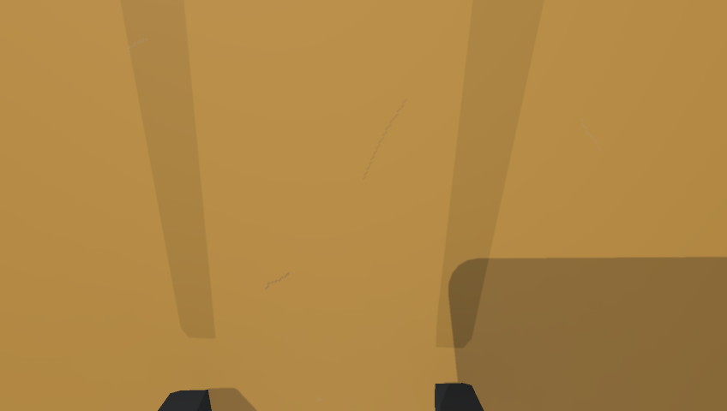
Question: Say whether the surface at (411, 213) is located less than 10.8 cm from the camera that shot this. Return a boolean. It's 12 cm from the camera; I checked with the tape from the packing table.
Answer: False.

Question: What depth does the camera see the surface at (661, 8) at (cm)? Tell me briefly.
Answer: That's 10.2 cm.

